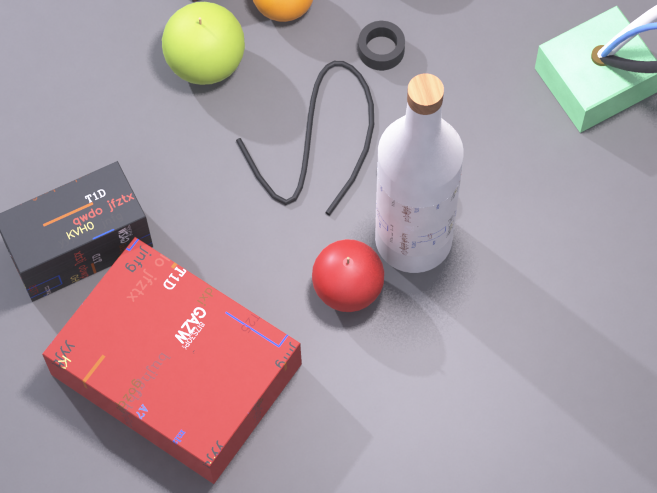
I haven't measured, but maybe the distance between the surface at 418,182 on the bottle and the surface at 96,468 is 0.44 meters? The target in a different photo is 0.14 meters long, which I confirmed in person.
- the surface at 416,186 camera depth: 1.6 meters
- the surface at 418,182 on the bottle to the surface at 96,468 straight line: 0.41 meters
